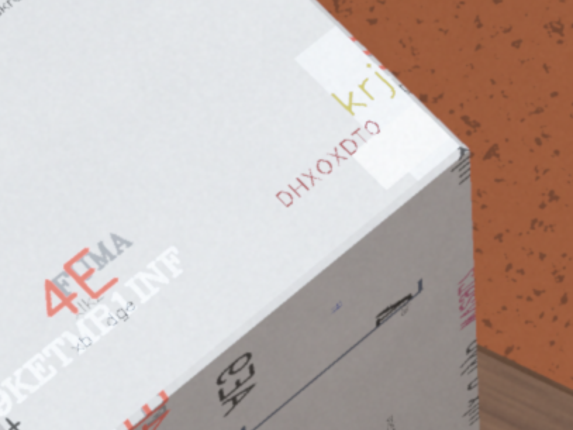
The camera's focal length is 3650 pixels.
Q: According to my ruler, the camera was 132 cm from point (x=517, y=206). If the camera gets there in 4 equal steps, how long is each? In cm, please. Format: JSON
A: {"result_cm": 33}
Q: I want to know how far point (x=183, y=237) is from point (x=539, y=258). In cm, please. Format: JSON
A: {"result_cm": 97.3}
